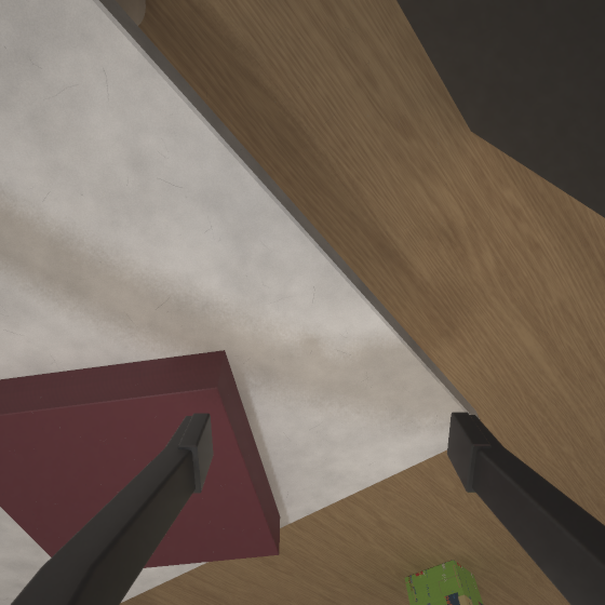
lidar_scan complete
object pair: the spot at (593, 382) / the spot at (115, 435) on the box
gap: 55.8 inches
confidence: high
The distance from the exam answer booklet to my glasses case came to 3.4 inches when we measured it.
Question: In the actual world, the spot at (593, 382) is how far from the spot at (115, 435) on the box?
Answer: The Euclidean distance from the spot at (115, 435) on the box to the spot at (593, 382) measures 55.8 inches.

